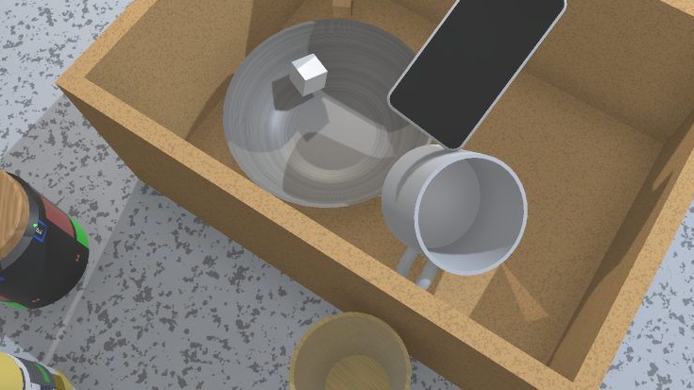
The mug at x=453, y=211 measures 11 cm across.
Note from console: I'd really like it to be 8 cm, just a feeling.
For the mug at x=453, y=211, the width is 11 cm.
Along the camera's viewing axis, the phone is 51 cm out.
